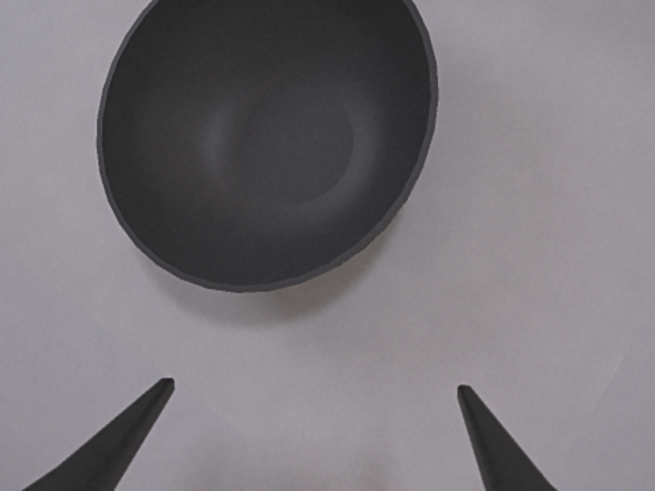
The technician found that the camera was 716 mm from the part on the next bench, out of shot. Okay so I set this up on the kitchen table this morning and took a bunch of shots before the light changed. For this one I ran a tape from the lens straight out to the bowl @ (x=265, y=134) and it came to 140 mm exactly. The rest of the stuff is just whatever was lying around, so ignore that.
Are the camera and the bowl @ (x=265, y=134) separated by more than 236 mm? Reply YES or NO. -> NO.
